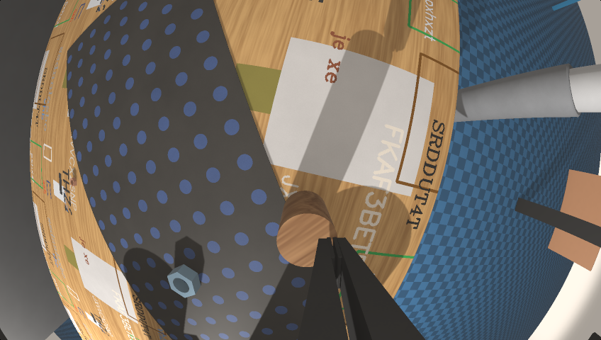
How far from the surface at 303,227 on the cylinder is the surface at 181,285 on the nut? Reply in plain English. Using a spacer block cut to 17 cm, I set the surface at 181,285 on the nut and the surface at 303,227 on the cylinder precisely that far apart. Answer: I get 17 cm.
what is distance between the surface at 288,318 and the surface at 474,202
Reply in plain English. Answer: It comes to 129.6 cm.
